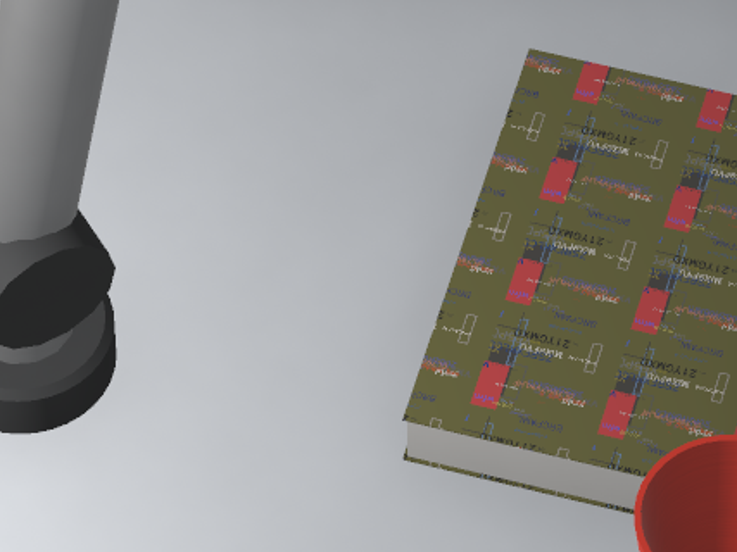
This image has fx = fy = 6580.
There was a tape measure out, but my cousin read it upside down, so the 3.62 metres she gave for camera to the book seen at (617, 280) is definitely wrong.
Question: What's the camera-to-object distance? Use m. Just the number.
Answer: 3.06

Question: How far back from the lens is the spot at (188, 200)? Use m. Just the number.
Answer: 3.13

